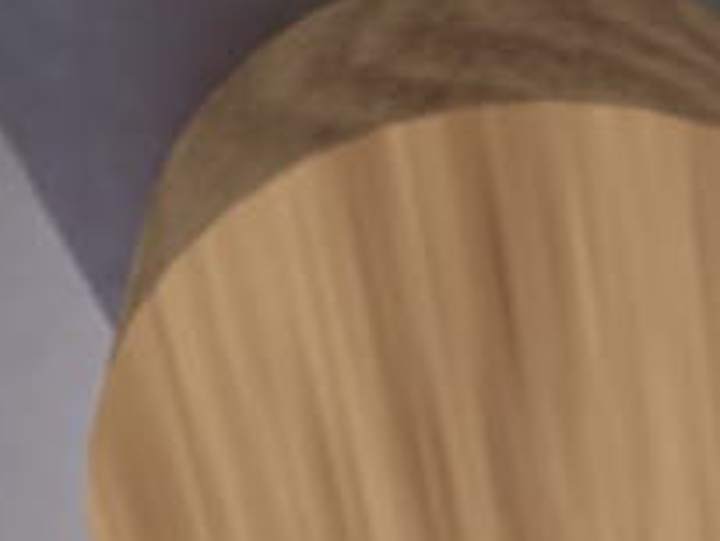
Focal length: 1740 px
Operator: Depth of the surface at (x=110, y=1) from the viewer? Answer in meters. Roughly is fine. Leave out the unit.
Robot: 0.12
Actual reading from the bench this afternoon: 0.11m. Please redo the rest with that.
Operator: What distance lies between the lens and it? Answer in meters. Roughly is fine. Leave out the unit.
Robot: 0.11
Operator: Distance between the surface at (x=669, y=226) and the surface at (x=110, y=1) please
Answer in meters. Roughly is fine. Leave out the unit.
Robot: 0.04
